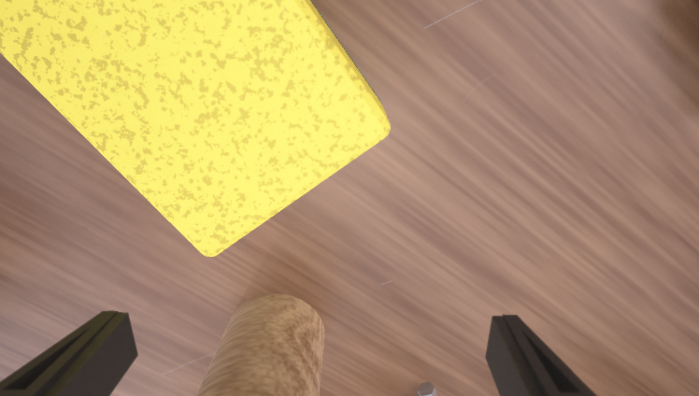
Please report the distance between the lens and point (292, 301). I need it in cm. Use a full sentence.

The distance between the lens and point (292, 301) is 17.7 cm.

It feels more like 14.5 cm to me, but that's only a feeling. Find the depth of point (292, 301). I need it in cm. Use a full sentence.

Point (292, 301) has a depth from the camera of 17.7 cm.

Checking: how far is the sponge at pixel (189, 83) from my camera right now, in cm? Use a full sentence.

Measured from the camera, the sponge at pixel (189, 83) is 10.8 cm away.

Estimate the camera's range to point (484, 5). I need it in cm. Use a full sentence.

The camera sees point (484, 5) at a depth of 13.5 cm.

